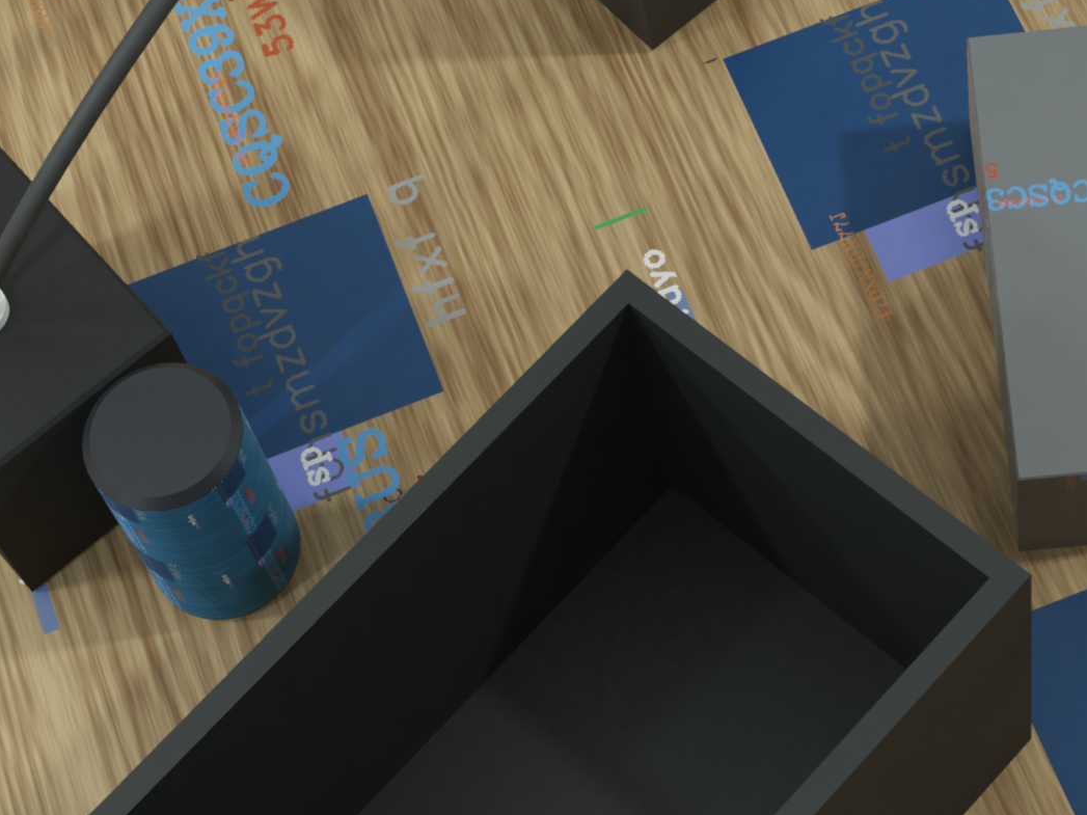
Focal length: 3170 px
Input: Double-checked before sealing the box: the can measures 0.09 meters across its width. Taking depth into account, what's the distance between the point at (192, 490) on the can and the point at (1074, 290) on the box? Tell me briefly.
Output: It comes to 0.51 meters.
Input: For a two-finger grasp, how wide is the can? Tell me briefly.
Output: Using the given value, 0.09 meters.
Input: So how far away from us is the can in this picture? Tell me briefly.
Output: The camera is 1.76 meters from the can.
